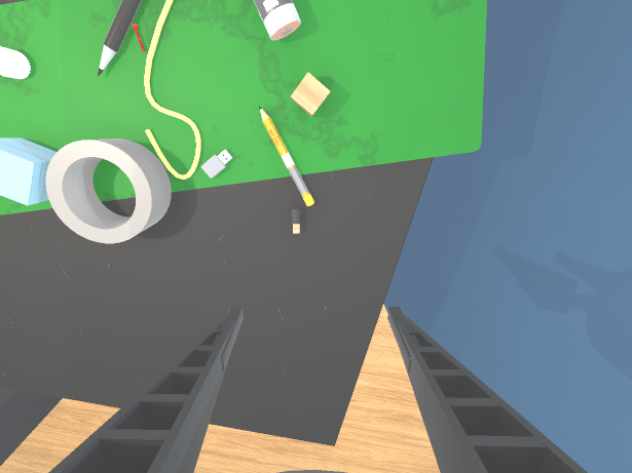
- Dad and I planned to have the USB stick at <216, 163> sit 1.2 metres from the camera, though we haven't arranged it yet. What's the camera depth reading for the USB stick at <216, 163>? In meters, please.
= 0.338
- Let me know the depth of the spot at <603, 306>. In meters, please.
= 0.354
